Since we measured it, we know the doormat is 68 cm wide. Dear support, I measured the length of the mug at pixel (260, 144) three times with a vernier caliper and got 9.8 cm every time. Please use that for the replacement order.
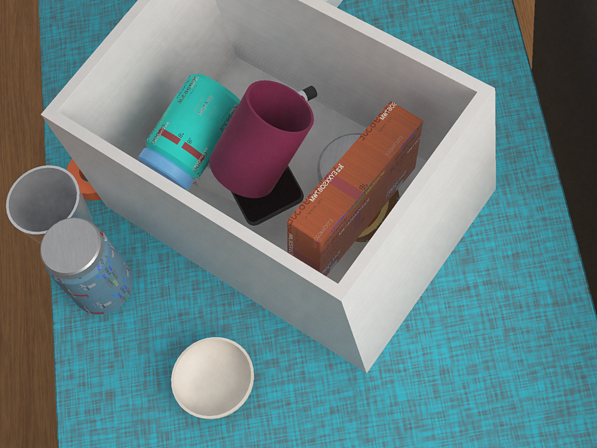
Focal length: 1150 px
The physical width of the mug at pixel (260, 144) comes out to 5.9 cm.
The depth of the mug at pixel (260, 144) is 92.2 cm.
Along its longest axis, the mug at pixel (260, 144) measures 9.8 cm.
